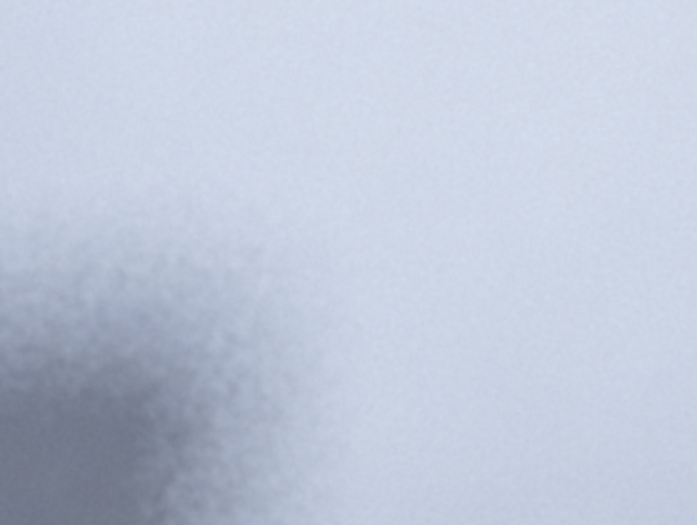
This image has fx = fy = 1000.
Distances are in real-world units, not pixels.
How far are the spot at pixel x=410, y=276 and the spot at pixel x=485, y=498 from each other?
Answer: 4.6 cm.
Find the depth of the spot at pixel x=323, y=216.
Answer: 15.5 cm.
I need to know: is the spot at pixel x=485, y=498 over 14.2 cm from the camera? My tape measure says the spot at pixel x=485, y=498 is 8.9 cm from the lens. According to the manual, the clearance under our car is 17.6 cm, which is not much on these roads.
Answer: No.
